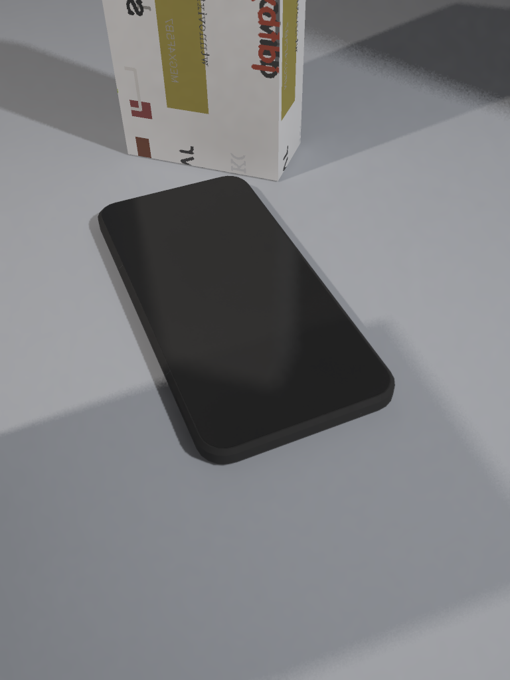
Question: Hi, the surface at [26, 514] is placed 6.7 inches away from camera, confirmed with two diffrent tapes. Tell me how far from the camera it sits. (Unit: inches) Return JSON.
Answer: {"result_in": 6.7}

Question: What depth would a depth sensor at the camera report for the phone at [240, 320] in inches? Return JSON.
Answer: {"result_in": 8.2}

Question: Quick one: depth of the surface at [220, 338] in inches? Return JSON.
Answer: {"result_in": 8}

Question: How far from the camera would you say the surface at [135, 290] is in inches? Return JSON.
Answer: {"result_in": 8.6}

